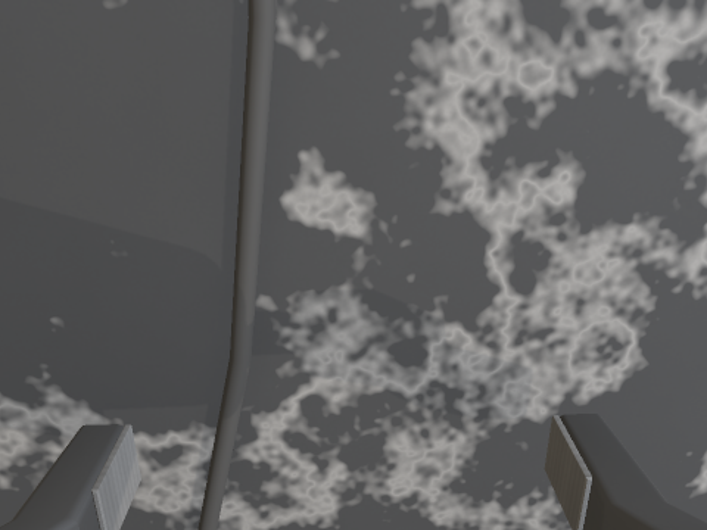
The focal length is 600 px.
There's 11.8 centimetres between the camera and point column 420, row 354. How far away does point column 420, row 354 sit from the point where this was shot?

11.8 centimetres

